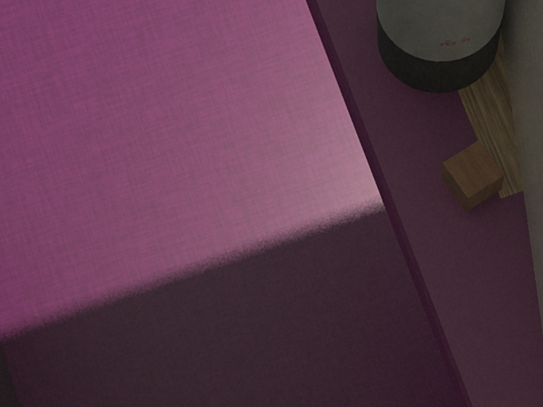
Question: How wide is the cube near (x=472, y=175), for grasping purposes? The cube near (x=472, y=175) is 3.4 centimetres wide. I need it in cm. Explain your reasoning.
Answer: Actual size ≈ 3.4 cm (given)
No estimate is needed, so the answer is 3.4 cm.
